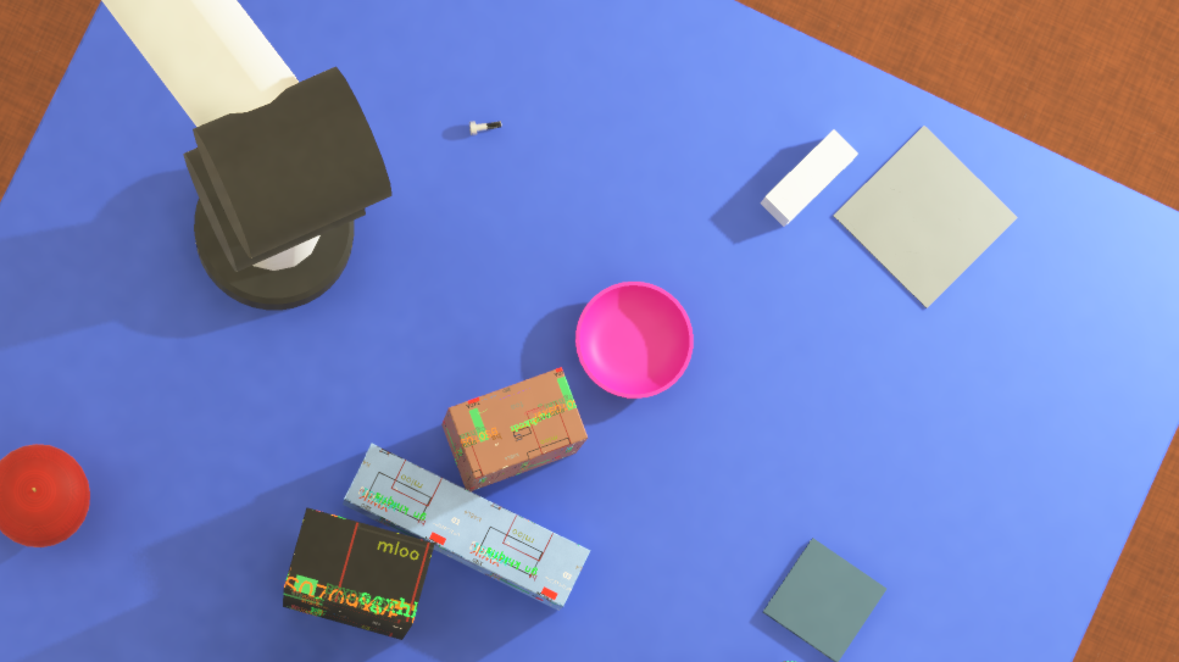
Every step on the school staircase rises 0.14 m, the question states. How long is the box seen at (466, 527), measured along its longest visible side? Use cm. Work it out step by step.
Distance ~ 234.4 cm
Edges: (356, 473), (575, 581)
Span in the image = sqrt((575 - 356)**2 + (581 - 473)**2) = 244 px
Focal length ~ 3080 px
Real span = distance * span in the image / focal length = 234.4 * 244 / 3080 = 18.6 cm
